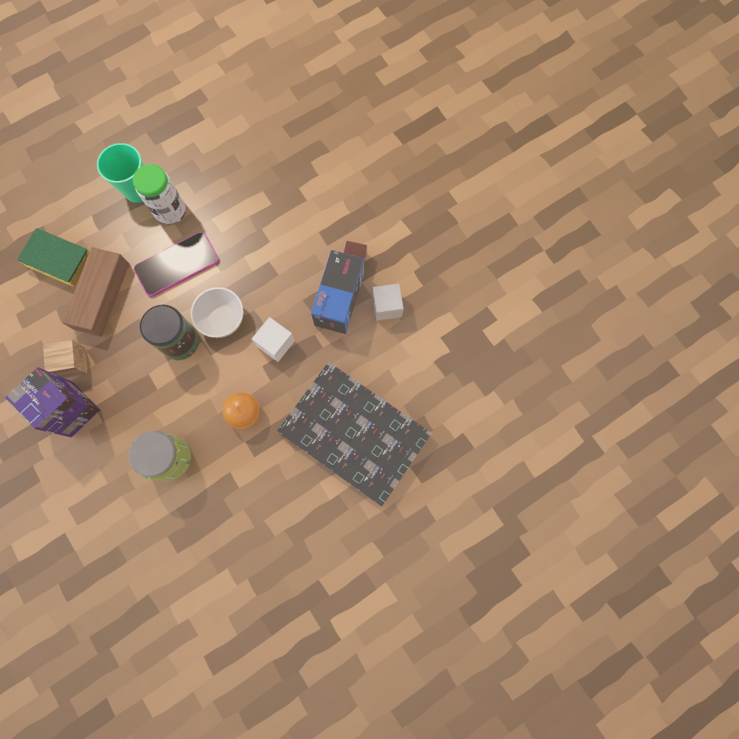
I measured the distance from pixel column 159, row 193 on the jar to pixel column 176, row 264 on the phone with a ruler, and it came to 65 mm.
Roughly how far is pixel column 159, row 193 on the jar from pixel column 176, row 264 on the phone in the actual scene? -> The Euclidean distance from pixel column 159, row 193 on the jar to pixel column 176, row 264 on the phone measures 65 mm.
